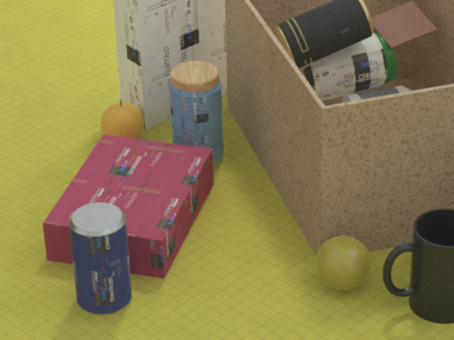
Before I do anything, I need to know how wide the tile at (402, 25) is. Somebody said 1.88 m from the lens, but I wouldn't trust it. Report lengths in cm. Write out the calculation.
Distance ≈ 193.3 cm
Opposite edges: (379, 33), (424, 15)
Apparent size = √((424 - 379)² + (33 - 15)²) = 48 px
Focal length ≈ 1380 px
Real size = distance × apparent size / focal length = 193.3 × 48 / 1380 = 6.7 cm
